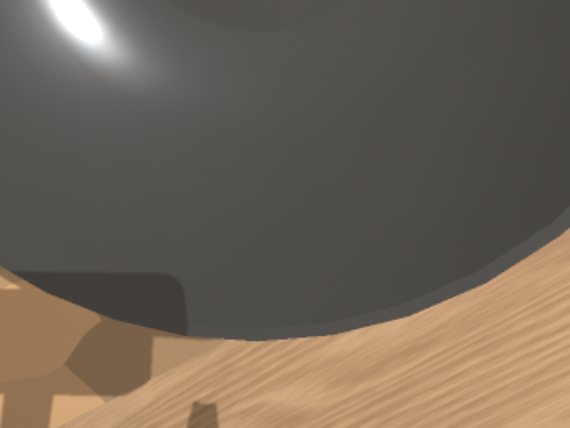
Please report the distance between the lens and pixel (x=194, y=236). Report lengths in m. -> 0.207 m
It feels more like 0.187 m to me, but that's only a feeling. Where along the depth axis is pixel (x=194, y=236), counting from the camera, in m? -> 0.207 m
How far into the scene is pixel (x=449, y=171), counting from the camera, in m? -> 0.193 m
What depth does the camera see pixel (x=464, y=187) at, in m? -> 0.188 m
